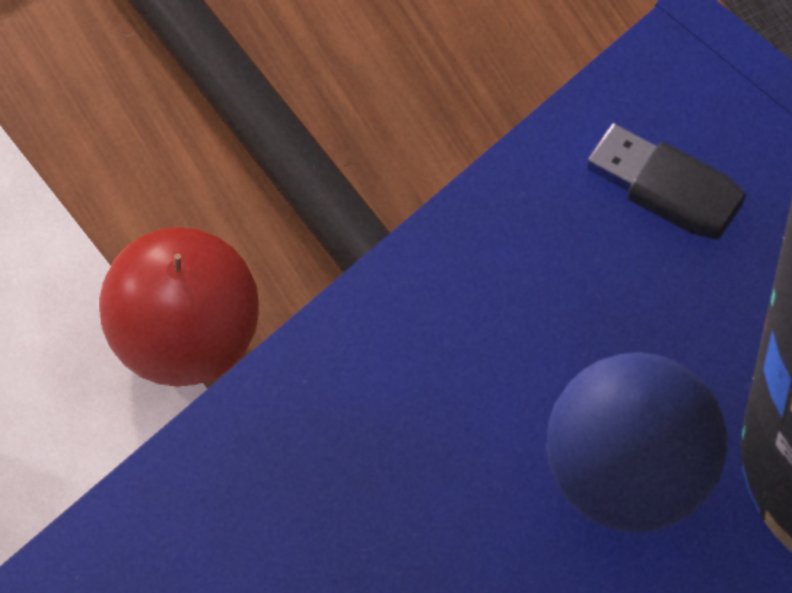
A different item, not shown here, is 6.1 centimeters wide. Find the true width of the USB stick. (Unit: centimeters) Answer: 1.6 centimeters
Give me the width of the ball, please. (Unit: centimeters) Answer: 3.9 centimeters
